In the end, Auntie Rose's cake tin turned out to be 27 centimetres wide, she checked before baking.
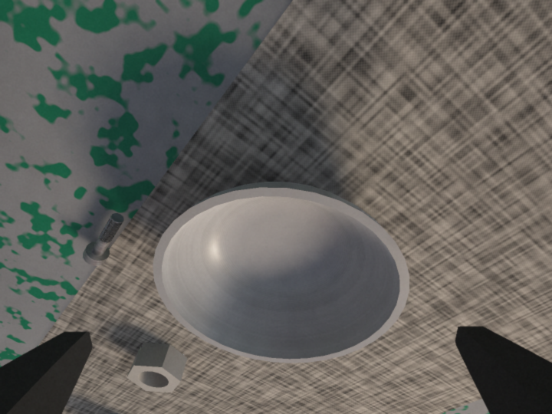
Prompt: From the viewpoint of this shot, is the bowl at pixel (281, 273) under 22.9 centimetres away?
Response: yes

